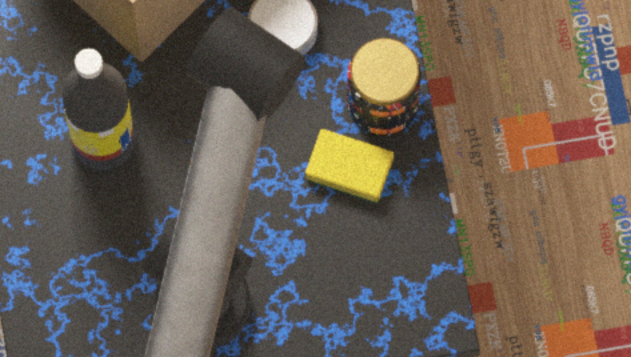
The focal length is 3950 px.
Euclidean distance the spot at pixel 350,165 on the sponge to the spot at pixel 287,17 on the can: 0.2 m
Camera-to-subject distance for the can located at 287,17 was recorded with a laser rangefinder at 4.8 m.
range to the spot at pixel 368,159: 4.75 m
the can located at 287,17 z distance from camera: 4.8 m
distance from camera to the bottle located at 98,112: 4.59 m
